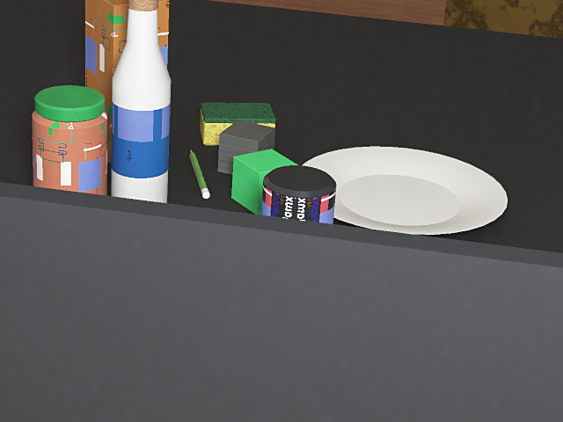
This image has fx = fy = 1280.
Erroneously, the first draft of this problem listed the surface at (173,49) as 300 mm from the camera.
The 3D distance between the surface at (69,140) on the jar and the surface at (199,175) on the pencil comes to 217 mm.
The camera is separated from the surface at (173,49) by 1840 mm.
